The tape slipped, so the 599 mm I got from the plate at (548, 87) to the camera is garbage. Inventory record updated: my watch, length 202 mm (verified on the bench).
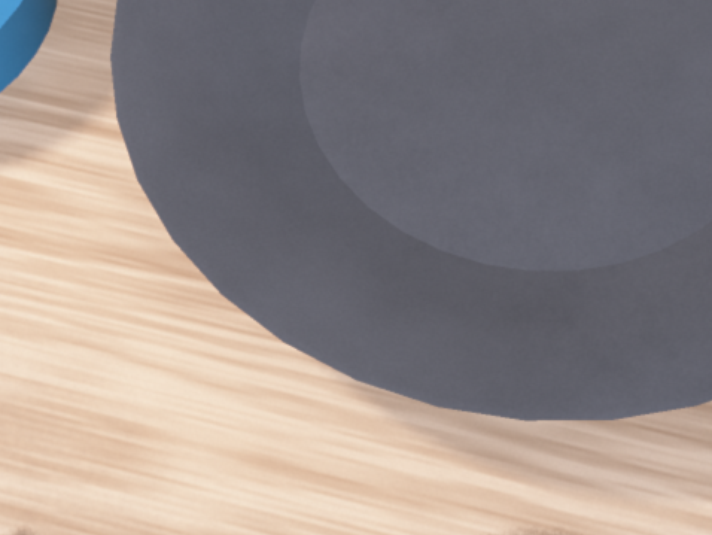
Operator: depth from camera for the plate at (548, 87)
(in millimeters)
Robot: 486 mm
